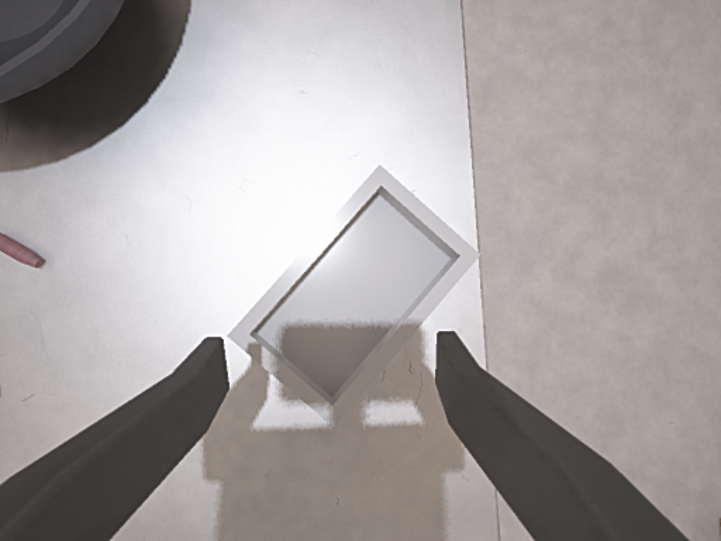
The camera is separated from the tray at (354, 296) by 0.214 m.
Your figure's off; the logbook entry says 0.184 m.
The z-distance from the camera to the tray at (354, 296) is 0.184 m.
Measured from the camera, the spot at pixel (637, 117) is 0.878 m away.
